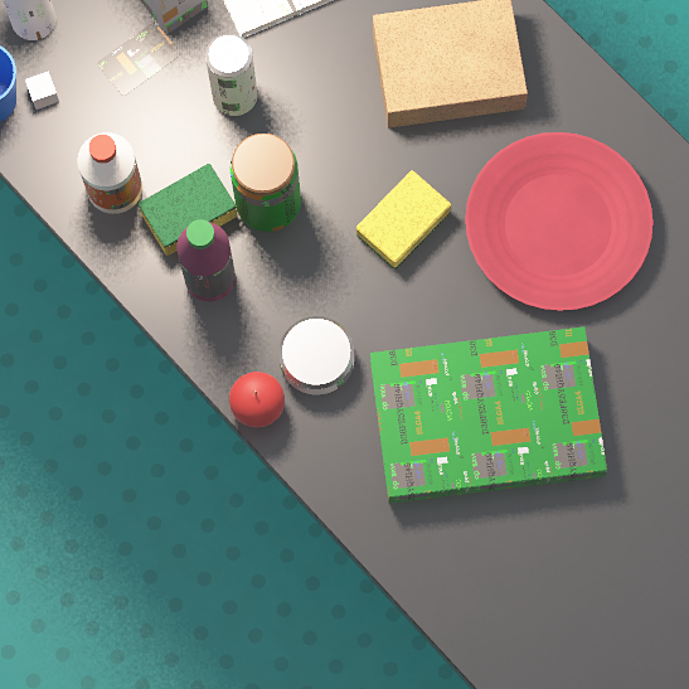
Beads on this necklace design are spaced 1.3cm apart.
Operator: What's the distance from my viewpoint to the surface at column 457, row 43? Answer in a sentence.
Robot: The z-distance from the camera to the surface at column 457, row 43 is 296cm.
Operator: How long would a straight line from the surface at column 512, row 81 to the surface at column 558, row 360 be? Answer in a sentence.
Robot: Measured point to point, the surface at column 512, row 81 and the surface at column 558, row 360 are 33cm apart.
